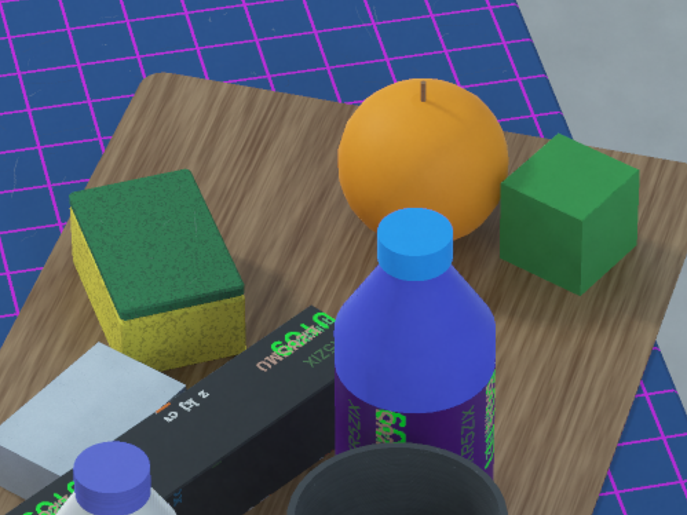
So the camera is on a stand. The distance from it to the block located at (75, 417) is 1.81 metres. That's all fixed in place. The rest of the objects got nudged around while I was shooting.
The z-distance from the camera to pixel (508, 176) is 1.89 metres.
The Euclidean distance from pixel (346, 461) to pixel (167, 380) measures 0.15 metres.
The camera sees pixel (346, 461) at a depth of 1.69 metres.
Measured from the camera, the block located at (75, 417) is 1.81 metres away.
